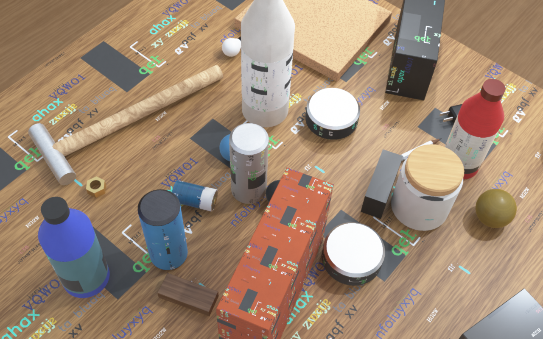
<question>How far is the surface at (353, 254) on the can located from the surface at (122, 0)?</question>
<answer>192.4 cm</answer>
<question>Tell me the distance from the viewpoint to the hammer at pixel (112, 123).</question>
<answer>105.3 cm</answer>
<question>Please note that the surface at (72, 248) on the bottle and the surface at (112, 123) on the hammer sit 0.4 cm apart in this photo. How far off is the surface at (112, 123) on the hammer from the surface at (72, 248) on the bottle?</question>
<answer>It looks closer to 29.4 cm, so I'd double-check that 0.4 cm.</answer>
